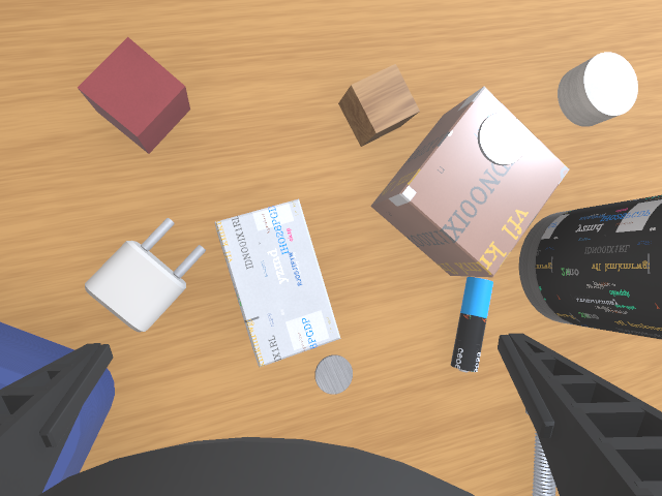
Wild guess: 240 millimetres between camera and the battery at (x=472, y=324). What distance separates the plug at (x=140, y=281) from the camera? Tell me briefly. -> Roughly 200 millimetres.
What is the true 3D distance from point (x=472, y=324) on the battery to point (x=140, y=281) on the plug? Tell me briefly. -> Somewhere around 167 millimetres.
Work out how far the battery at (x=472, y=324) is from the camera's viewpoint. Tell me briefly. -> It's 247 millimetres away.
